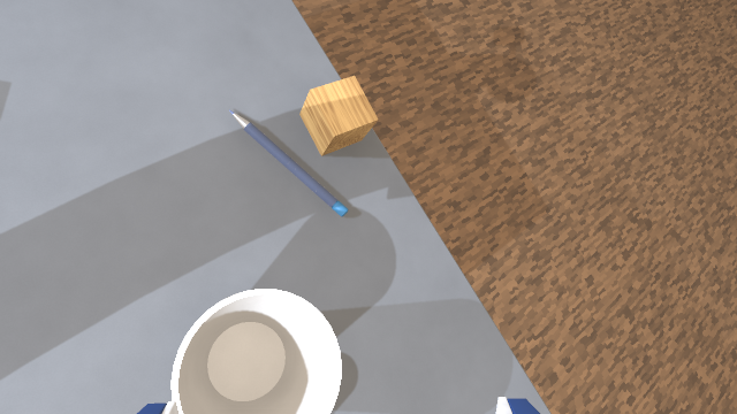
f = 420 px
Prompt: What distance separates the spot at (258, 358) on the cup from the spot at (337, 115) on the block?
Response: Looks like 180 millimetres.

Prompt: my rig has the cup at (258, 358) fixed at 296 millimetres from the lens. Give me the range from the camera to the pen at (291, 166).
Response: The camera is 338 millimetres from the pen at (291, 166).

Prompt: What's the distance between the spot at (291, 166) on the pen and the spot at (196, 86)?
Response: I get 99 millimetres.

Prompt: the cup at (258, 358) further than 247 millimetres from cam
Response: Yep

